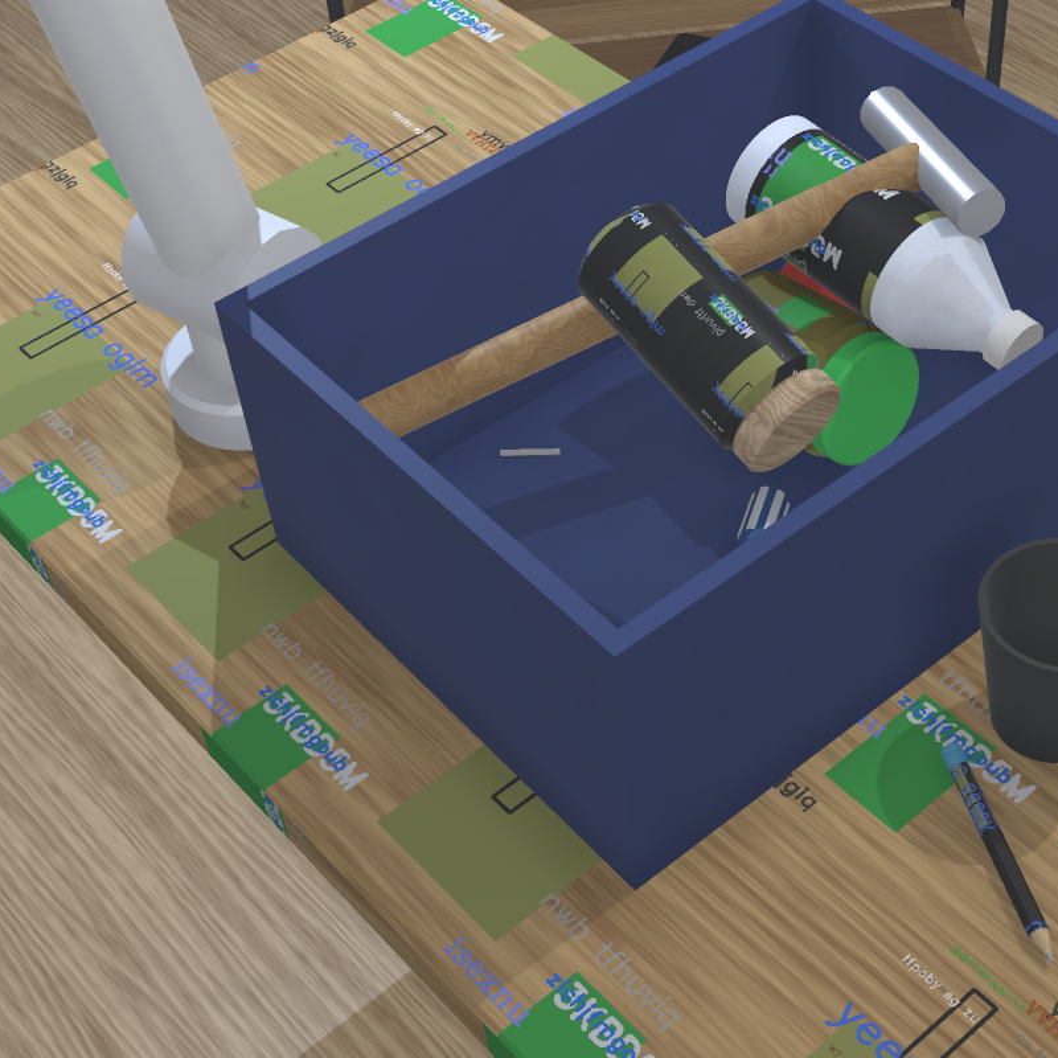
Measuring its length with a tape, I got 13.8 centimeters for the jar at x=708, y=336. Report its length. 13.8 centimeters
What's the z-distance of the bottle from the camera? 97 centimeters
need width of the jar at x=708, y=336 5.9 centimeters
